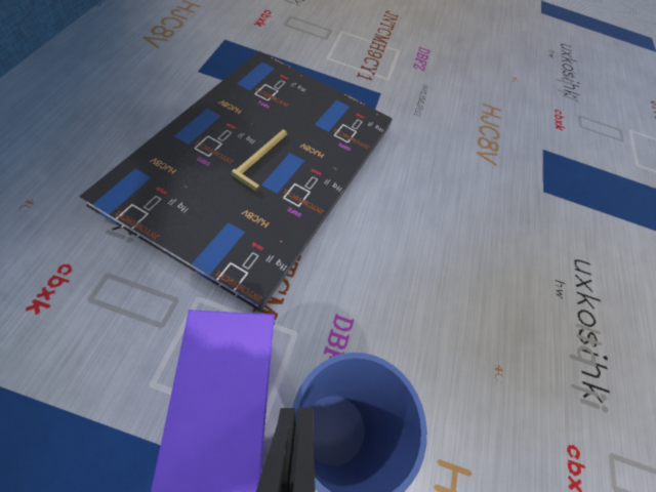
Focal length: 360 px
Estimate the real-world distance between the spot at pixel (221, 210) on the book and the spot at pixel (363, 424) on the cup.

19cm

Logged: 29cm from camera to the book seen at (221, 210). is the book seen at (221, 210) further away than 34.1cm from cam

no

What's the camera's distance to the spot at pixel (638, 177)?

41.3cm

